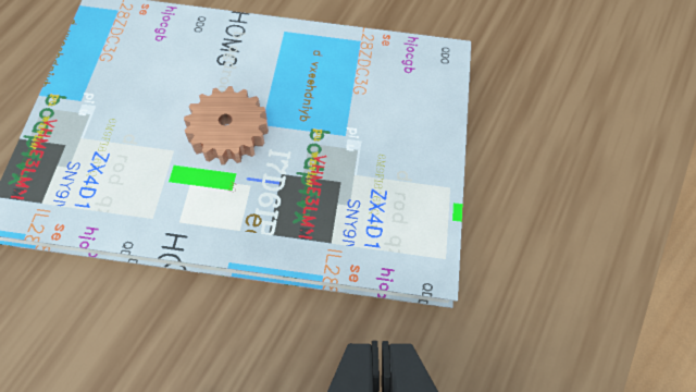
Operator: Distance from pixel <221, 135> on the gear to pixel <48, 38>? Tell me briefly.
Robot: Pixel <221, 135> on the gear and pixel <48, 38> are 11.6 cm apart.
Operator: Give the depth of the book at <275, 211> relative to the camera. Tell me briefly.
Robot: The book at <275, 211> is at a depth of 23.8 cm.
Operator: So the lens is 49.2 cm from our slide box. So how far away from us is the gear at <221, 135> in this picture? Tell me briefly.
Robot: The depth of the gear at <221, 135> is 24.4 cm.
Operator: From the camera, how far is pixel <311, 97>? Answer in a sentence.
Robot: Seen from the camera, pixel <311, 97> lies at a depth of 26.4 cm.
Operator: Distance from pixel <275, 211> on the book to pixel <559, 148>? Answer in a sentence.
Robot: Measured point to point, pixel <275, 211> on the book and pixel <559, 148> are 13.3 cm apart.
